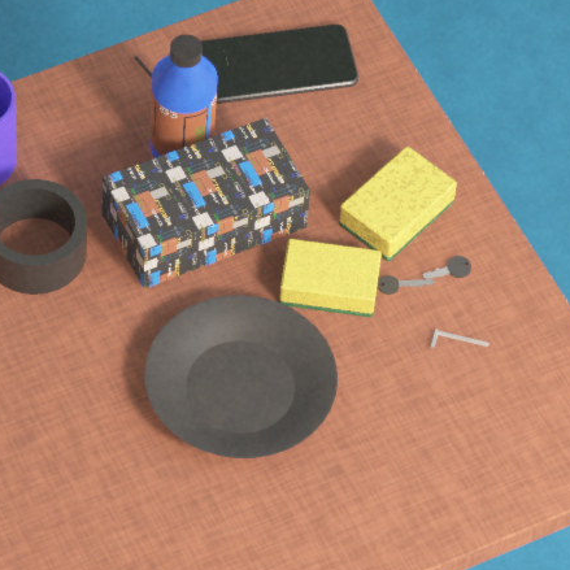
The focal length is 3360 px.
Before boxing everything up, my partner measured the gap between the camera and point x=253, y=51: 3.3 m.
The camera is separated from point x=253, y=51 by 3.3 m.
